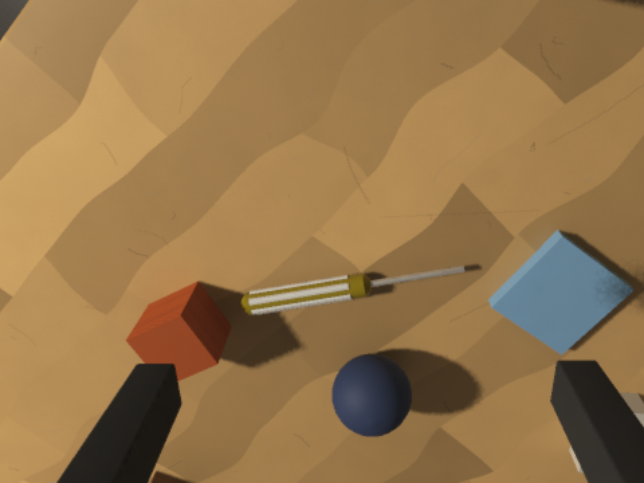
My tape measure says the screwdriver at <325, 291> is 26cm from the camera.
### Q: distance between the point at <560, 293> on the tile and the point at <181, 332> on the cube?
17.5cm

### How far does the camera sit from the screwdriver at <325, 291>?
26cm

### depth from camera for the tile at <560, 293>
25.7cm

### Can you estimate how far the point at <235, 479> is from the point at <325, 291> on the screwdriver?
15cm

